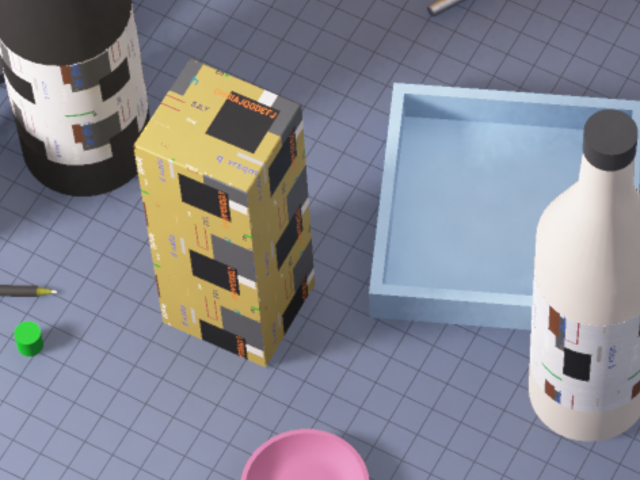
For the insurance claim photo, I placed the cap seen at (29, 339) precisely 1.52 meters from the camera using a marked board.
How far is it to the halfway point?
0.76 meters
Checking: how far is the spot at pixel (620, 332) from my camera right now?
~1.4 meters
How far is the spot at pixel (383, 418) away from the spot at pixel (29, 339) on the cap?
~0.19 meters
